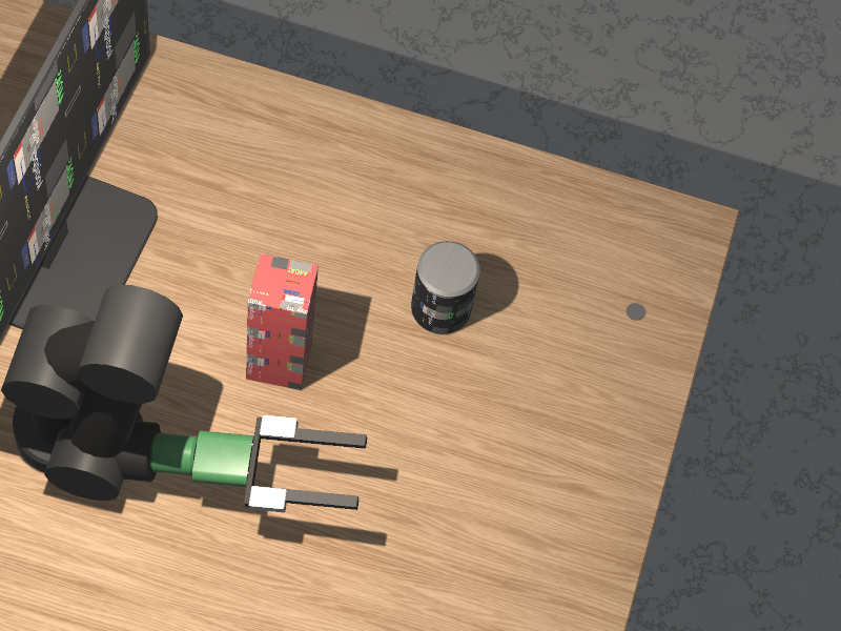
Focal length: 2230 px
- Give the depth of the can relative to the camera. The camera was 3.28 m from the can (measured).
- 3.28 m
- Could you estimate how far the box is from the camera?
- 3.14 m
